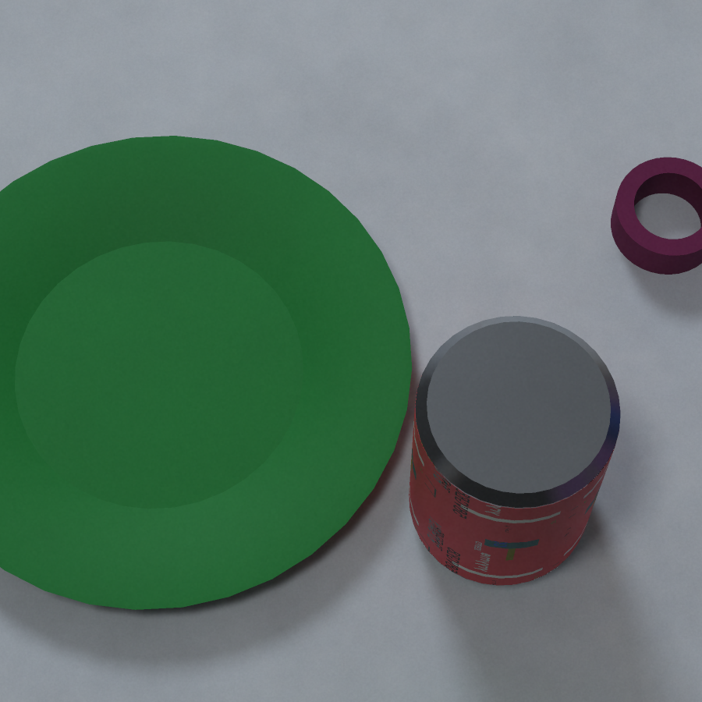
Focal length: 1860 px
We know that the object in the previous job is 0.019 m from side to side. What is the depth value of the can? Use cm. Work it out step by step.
True span ≈ 7.1 cm
Edges: (412, 440), (608, 462)
Apparent span = sqrt((608 - 412)^2 + (462 - 440)^2) = 197 px
Depth = focal length * true span / apparent span = 1860 * 7.1 / 197 = 67.0 cm
